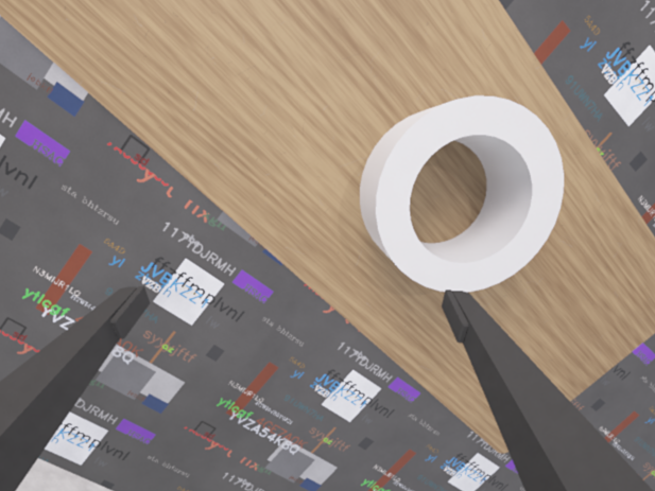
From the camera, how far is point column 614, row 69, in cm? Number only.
23.2
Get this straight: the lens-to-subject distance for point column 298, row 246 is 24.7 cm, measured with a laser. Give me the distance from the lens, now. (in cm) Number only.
24.7
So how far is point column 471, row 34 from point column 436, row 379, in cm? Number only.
27
